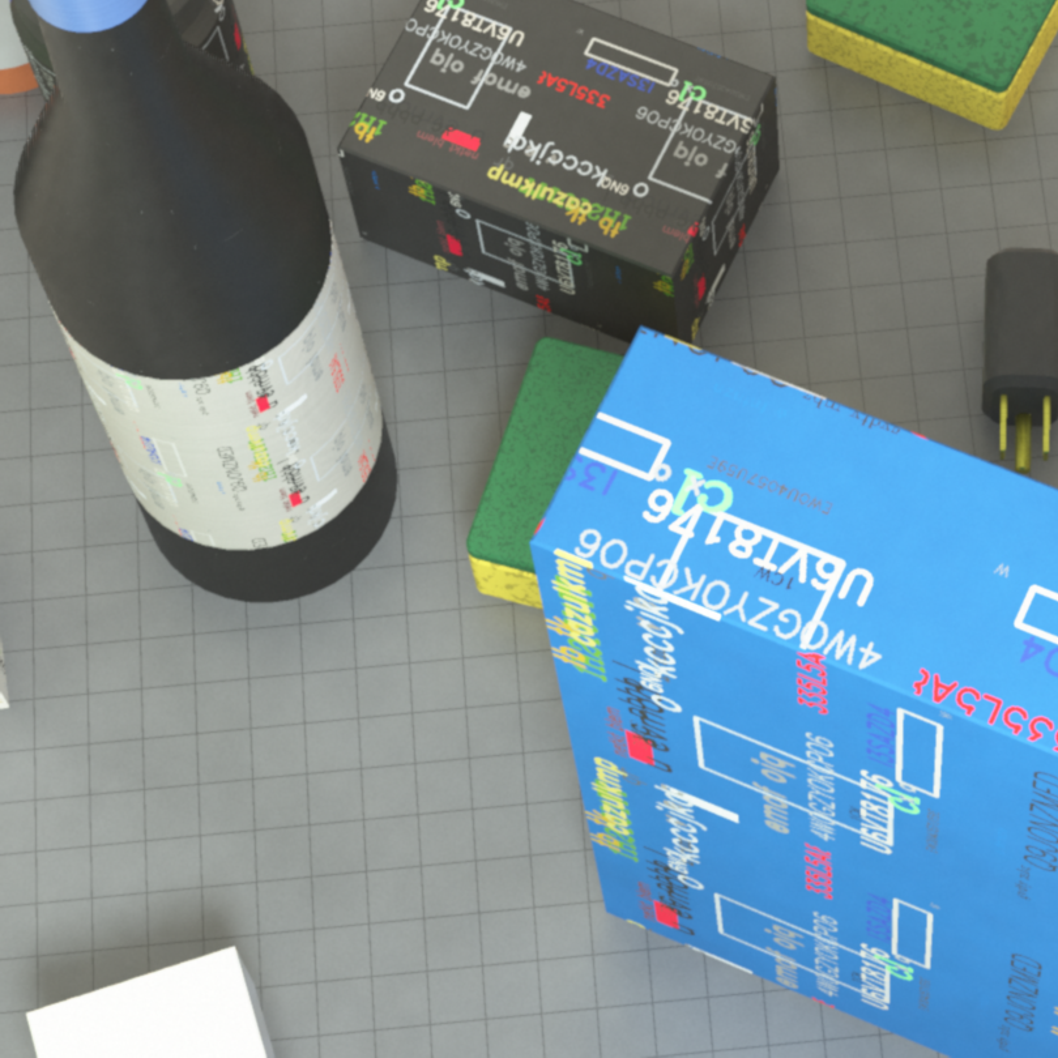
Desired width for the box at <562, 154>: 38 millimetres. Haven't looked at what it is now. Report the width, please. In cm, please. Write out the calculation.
Distance ~ 111.7 cm
Edges: (374, 81), (749, 228)
Size in the image = sqrt((749 - 374)**2 + (228 - 81)**2) = 403 px
Focal length ~ 3720 px
Physical size = distance * size in the image / focal length = 111.7 * 403 / 3720 = 12.1 cm
